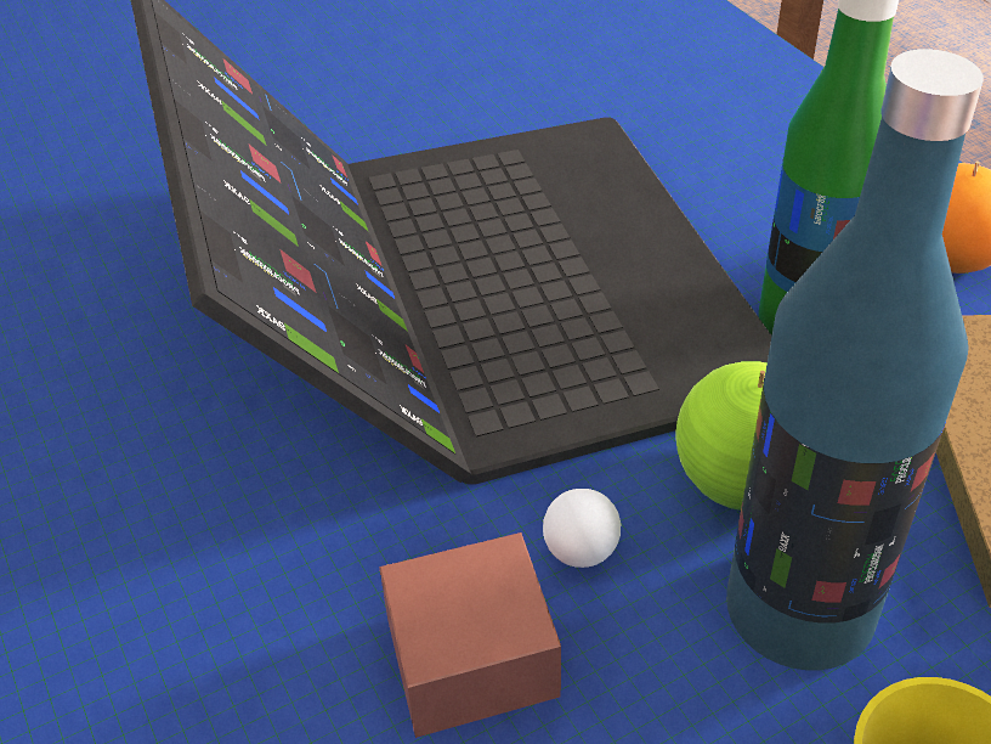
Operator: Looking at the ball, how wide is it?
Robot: ~3.8 cm
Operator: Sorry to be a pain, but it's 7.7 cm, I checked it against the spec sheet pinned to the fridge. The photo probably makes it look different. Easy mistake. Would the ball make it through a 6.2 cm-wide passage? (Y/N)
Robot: N
